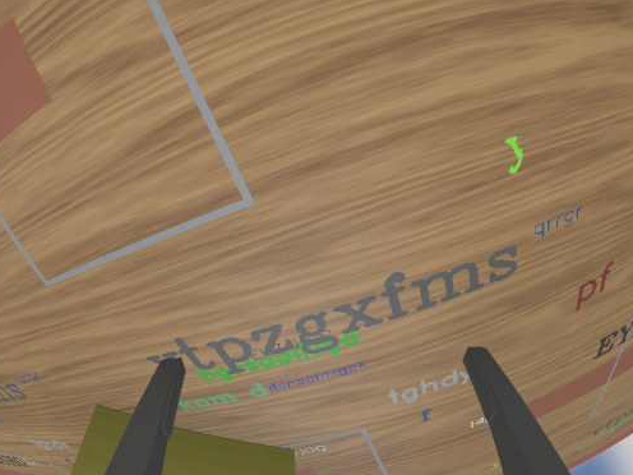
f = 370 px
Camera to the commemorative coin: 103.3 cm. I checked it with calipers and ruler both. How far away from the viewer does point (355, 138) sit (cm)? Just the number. 7.5
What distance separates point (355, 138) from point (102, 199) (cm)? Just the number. 6
